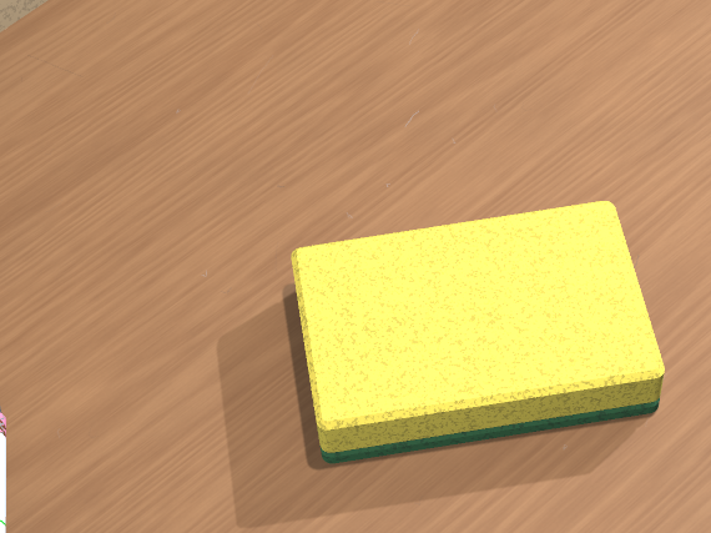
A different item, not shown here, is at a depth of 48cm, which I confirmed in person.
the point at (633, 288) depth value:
52.6cm
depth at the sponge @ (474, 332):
52cm
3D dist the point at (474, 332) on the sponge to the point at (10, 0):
24.3cm
